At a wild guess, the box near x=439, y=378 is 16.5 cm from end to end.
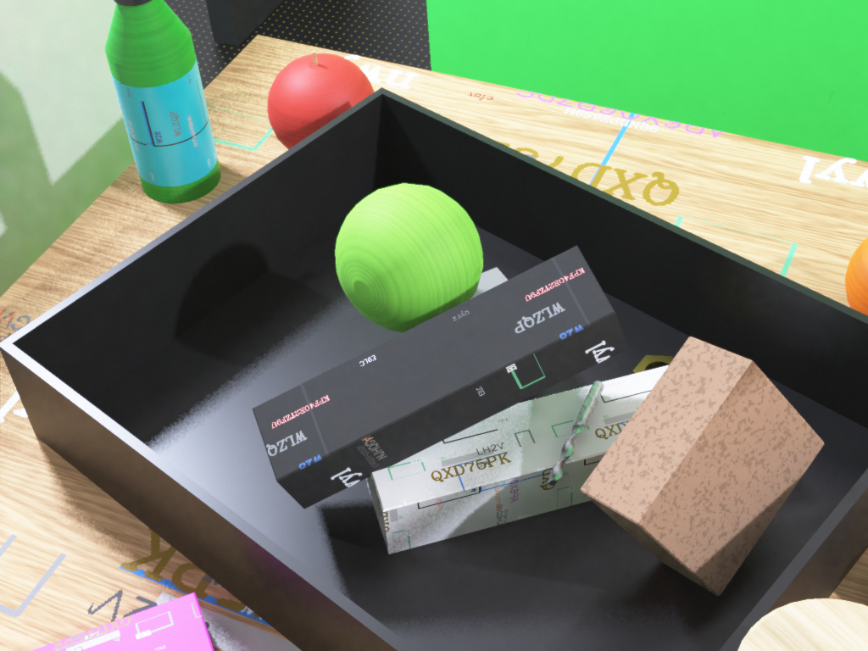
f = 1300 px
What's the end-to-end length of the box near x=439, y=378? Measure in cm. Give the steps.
Distance ≈ 63.8 cm
Edges: (270, 462), (604, 295)
Span in the image = √((604 - 270)² + (462 - 295)²) = 373 px
Actual span = distance × span in the image / focal length = 63.8 × 373 / 1300 = 18.3 cm
